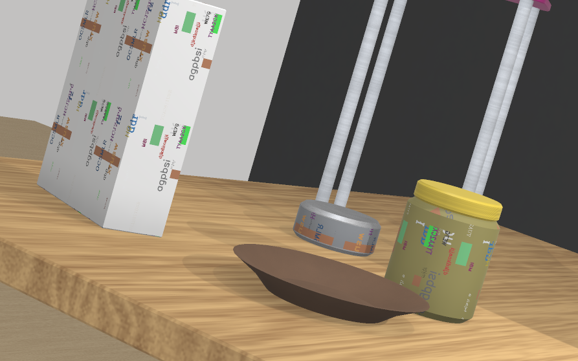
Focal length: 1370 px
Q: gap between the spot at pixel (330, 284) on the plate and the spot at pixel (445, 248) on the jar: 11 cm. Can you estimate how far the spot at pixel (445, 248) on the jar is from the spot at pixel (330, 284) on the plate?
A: 11 cm
